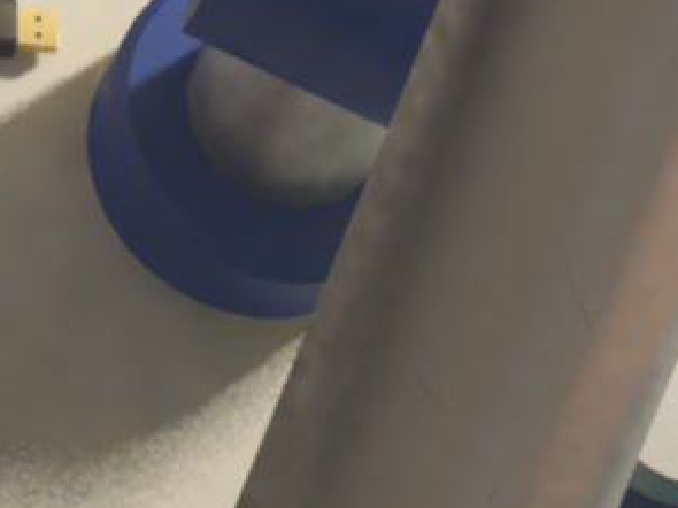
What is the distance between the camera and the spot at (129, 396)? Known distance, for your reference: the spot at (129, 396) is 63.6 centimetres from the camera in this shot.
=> 63.6 centimetres.
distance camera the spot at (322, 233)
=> About 63.4 centimetres.
